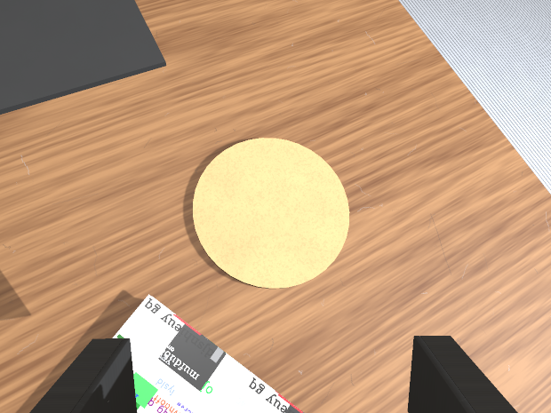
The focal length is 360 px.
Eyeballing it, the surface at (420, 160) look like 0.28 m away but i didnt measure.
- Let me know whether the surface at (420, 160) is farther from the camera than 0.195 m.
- yes
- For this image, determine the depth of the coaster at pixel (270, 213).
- 0.213 m
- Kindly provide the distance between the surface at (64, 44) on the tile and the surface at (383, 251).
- 0.242 m
